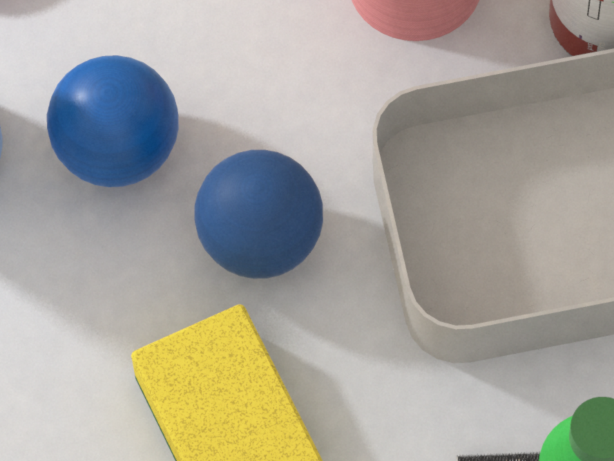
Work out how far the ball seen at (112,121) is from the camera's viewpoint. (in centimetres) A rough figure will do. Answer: Looks like 171 centimetres.
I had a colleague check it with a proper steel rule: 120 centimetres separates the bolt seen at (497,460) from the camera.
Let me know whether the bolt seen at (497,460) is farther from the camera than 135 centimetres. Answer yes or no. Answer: No
